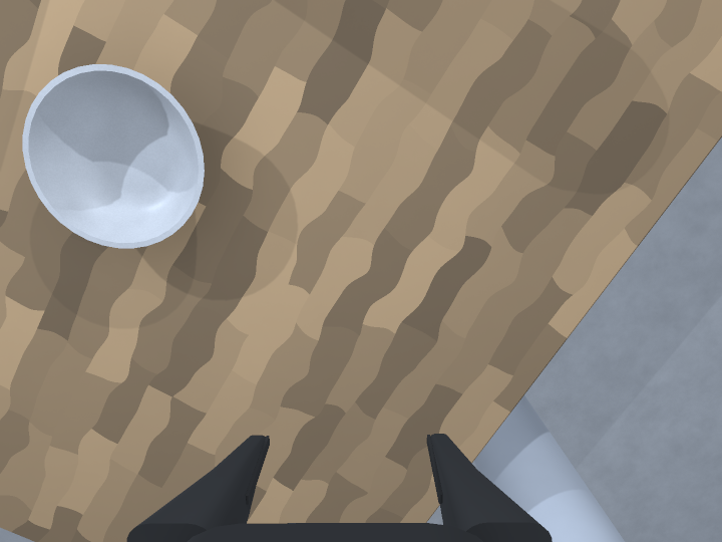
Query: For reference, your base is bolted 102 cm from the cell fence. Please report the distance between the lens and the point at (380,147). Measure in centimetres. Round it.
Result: Around 26 cm
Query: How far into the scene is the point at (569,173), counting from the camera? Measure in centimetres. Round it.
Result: Around 26 cm
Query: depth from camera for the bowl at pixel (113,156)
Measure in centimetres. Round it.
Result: Around 25 cm
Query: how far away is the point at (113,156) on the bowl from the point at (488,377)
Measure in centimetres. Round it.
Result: Around 27 cm
